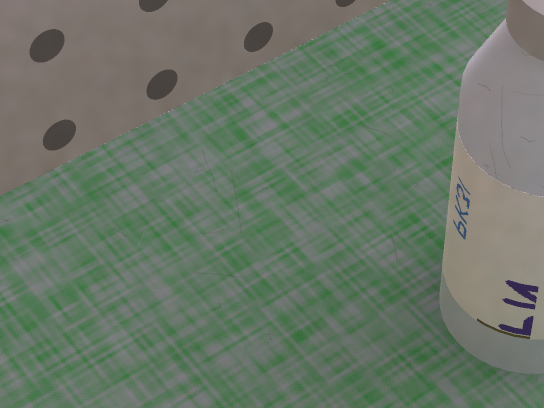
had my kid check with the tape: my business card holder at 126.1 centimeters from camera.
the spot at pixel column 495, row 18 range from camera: 54.2 centimeters
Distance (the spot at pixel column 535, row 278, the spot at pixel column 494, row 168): 3.6 centimeters
